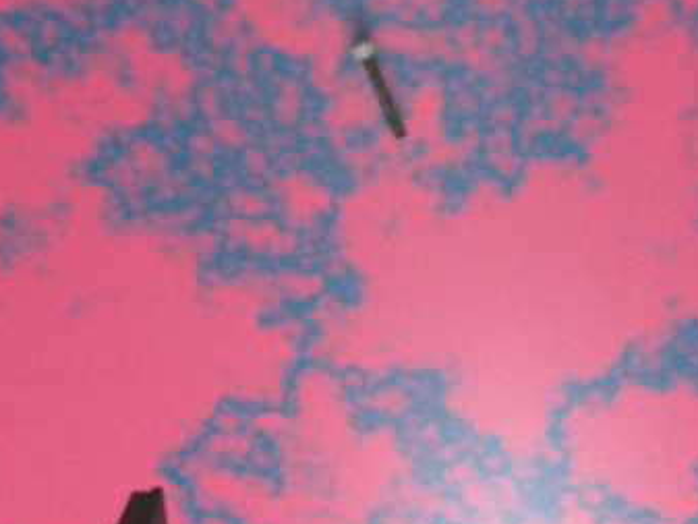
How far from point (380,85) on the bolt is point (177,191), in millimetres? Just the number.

99

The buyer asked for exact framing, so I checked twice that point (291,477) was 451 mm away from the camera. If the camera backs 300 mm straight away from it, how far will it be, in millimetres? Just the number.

751

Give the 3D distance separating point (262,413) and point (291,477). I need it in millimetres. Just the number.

40

